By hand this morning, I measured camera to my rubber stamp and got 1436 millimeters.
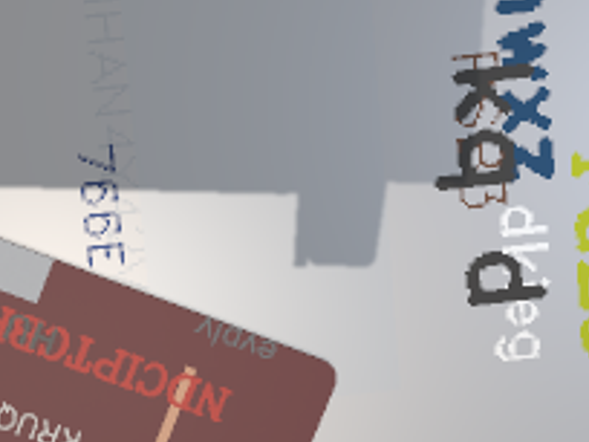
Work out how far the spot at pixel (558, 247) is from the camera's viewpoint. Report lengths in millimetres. 217
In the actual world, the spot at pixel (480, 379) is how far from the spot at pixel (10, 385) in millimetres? 79
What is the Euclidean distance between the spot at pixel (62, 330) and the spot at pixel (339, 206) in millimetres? 50
